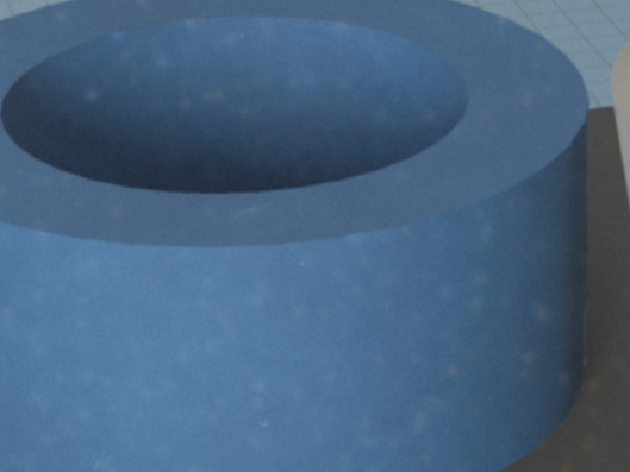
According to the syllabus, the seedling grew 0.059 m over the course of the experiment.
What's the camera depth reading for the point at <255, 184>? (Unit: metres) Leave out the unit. 0.543
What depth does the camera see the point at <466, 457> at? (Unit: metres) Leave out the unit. 0.472
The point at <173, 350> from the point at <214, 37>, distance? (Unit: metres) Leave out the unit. 0.095
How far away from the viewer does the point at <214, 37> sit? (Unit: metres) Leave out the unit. 0.532
